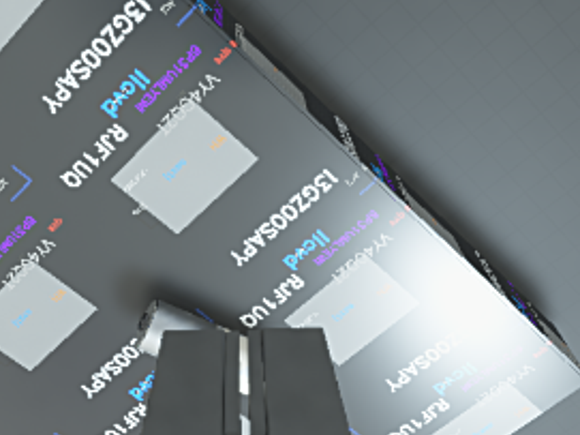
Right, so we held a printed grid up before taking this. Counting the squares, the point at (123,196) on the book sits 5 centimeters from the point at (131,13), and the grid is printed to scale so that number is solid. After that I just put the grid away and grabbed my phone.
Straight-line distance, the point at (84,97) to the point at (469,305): 13 centimeters.
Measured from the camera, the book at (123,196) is 19 centimeters away.
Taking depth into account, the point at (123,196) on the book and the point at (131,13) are 5 centimeters apart.
